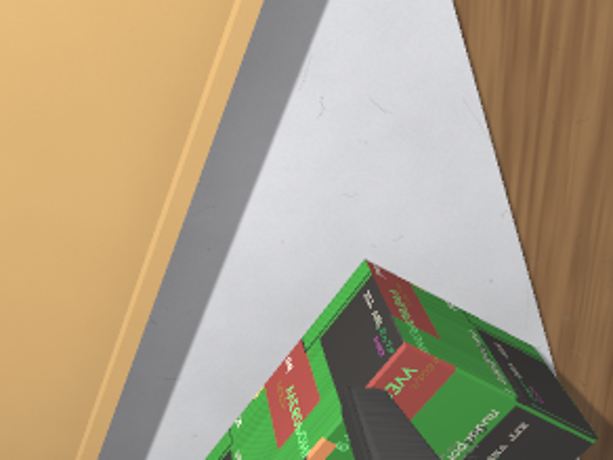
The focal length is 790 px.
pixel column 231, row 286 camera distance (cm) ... 23
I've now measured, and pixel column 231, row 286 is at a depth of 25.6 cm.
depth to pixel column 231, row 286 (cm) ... 25.6
